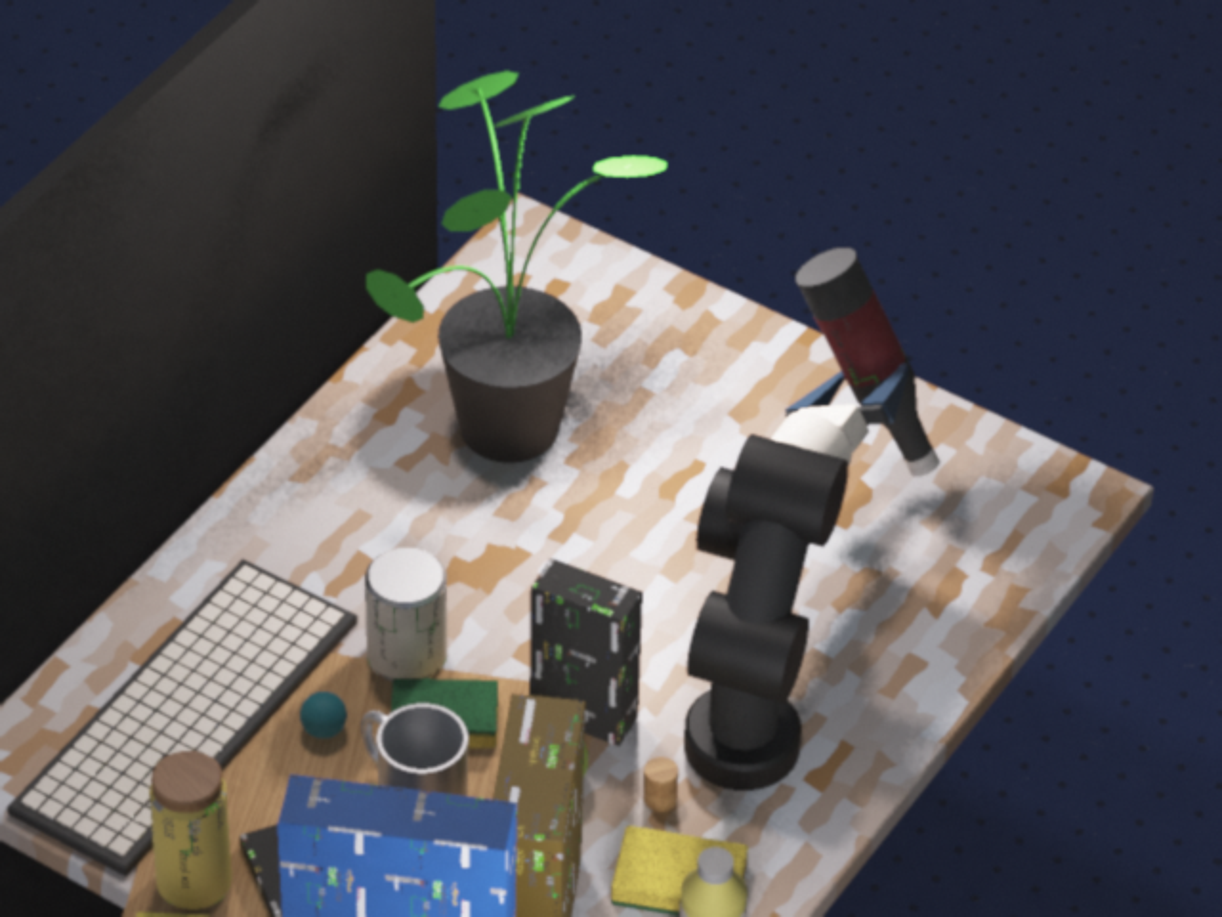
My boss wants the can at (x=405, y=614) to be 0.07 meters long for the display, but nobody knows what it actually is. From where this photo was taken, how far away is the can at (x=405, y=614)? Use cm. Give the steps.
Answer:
Actual span ≈ 11.8 cm
Edge pixels: (405, 549), (405, 677)
Apparent span = 677 - 549 = 128 px
Focal length ≈ 4510 px
Distance from the camera = focal length × actual span / apparent span = 4510 × 11.8 / 128 = 415.8 cm
